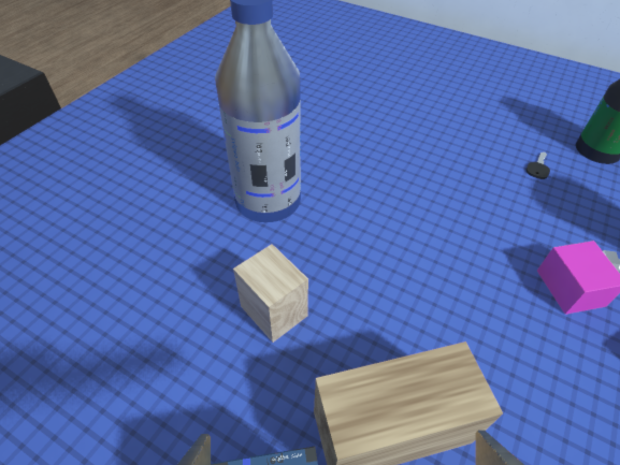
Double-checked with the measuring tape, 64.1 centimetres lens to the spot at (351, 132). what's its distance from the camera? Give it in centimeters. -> Using the given value, 64.1 centimetres.
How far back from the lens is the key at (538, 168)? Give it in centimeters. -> Depth: 59.1 centimetres.
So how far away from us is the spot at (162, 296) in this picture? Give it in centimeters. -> 45.8 centimetres.
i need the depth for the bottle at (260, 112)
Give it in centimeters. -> The camera is 40.9 centimetres from the bottle at (260, 112).
